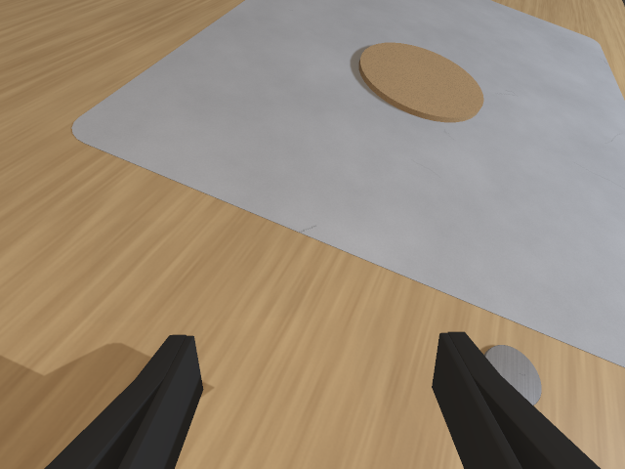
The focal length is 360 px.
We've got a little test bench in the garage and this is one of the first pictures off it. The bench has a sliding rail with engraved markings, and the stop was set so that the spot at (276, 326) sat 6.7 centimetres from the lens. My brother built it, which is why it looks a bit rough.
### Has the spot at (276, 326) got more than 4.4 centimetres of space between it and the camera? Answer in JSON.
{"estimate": true}

